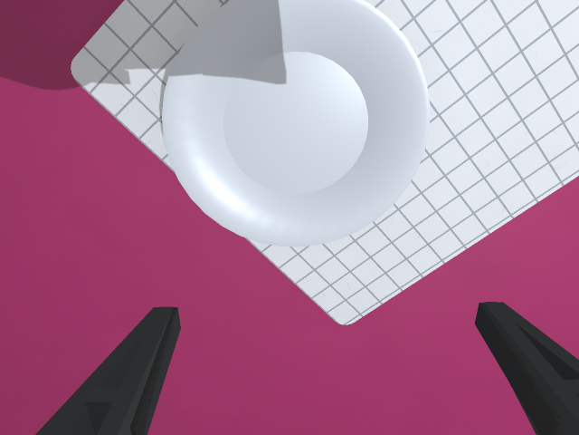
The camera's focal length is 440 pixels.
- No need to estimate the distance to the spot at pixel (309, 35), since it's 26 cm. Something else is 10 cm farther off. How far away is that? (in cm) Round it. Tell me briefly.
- That comes to 36 cm.
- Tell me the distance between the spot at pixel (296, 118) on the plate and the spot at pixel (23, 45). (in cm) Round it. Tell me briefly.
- I get 17 cm.
